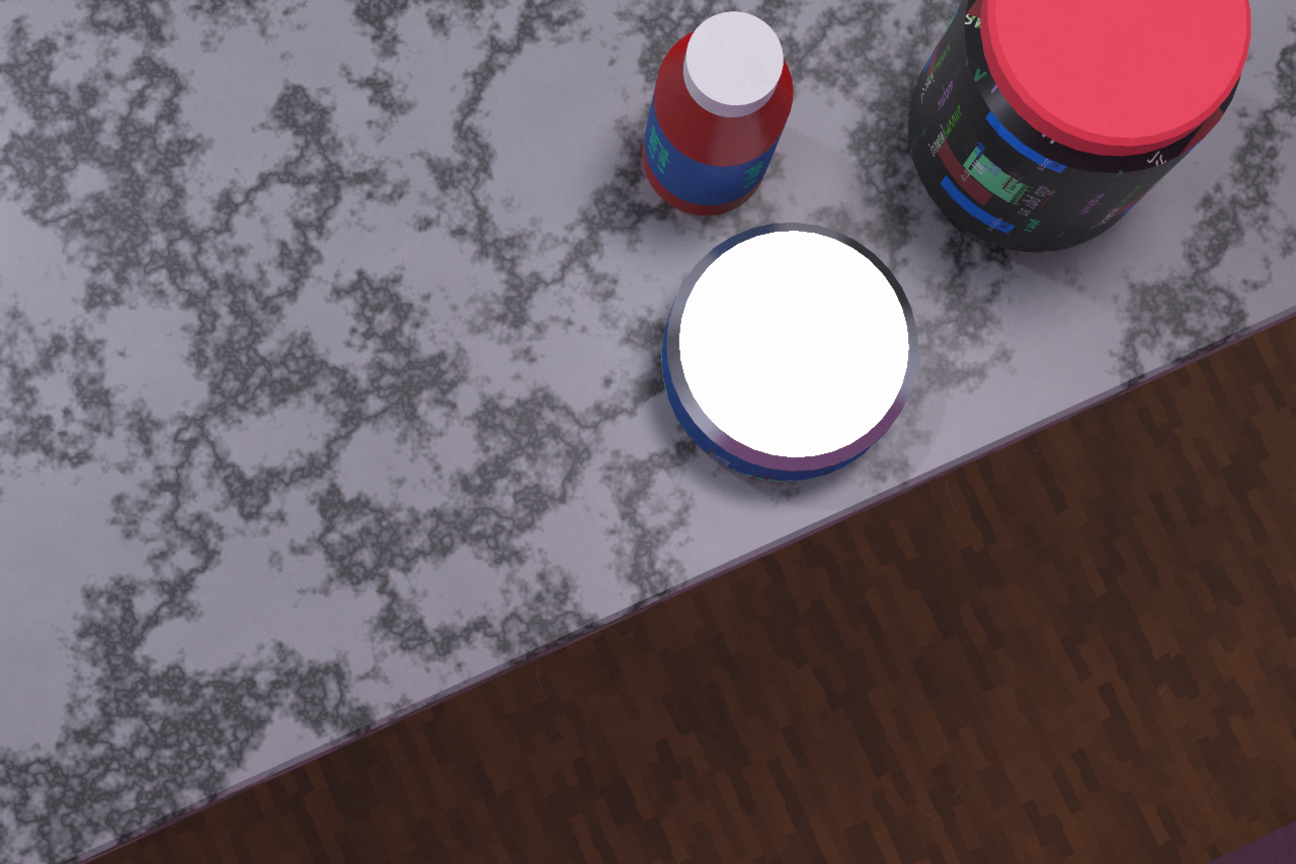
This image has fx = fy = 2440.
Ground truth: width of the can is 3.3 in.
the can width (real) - 3.3 in
